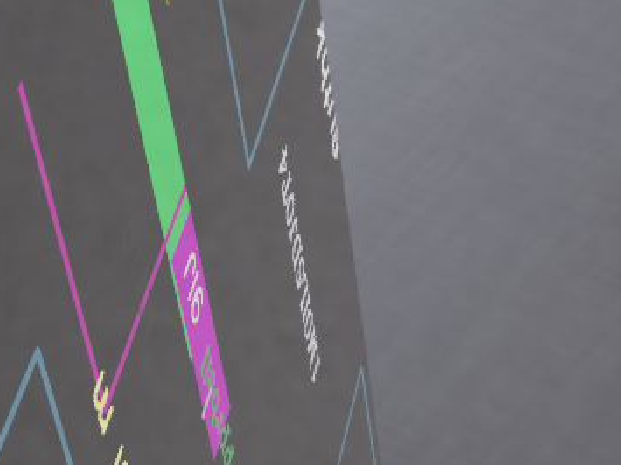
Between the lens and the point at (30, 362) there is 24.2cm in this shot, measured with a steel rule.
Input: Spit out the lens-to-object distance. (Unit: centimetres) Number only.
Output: 24.2
